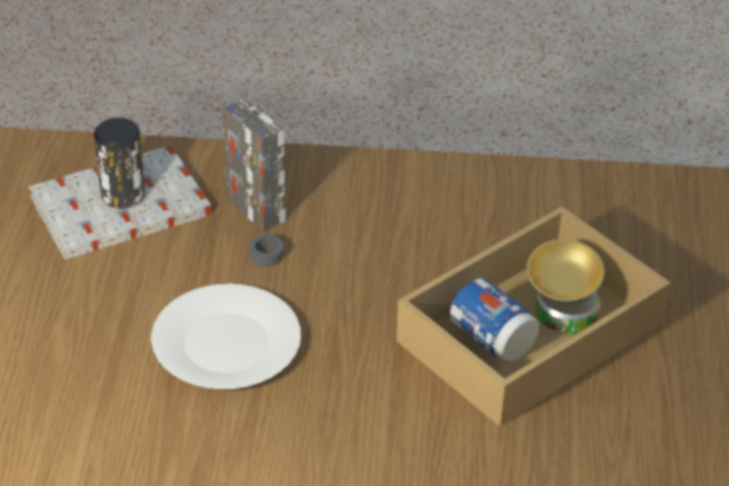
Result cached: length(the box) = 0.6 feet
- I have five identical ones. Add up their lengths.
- That comes to 3 feet.
